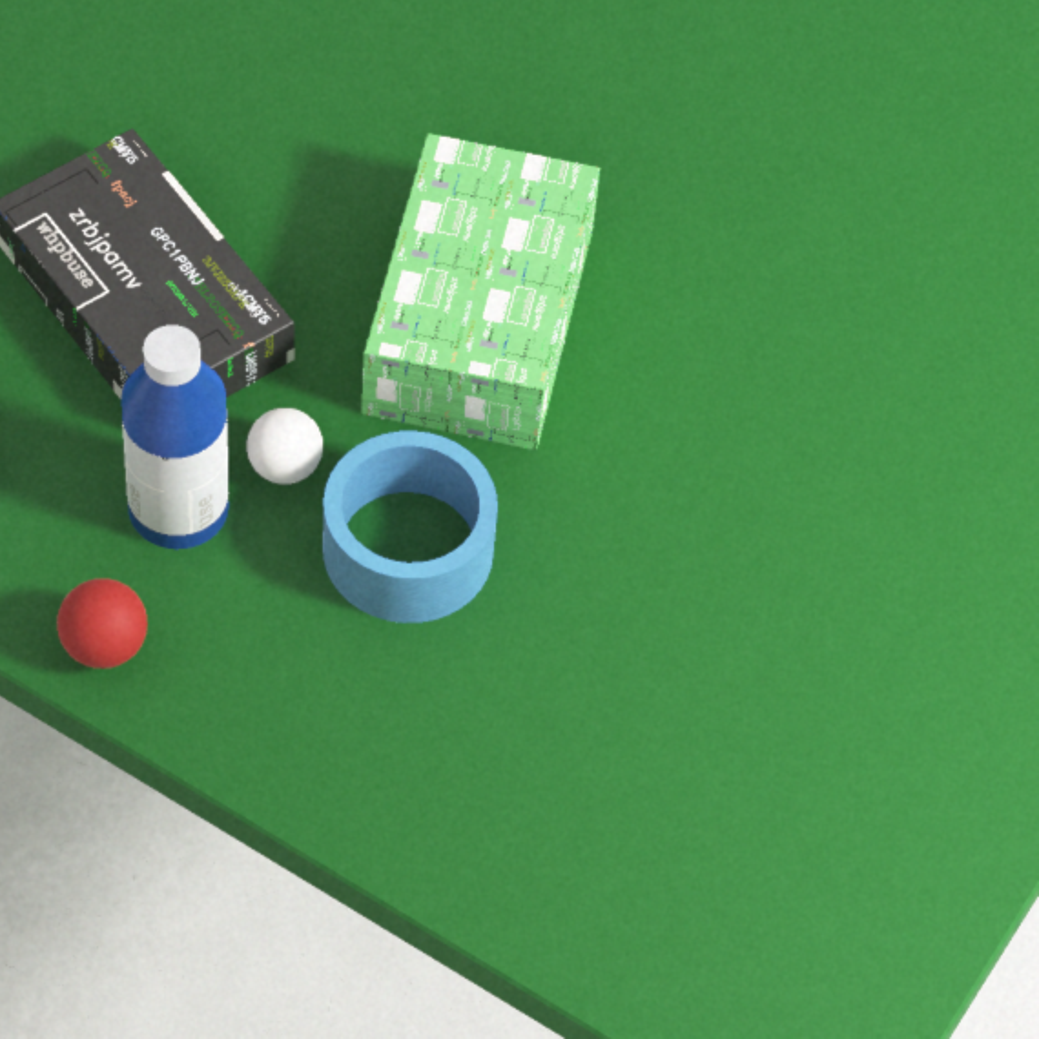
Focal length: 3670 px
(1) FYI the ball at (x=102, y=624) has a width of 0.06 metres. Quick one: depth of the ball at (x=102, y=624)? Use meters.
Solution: 2.51 metres
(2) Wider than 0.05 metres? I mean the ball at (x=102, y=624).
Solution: yes
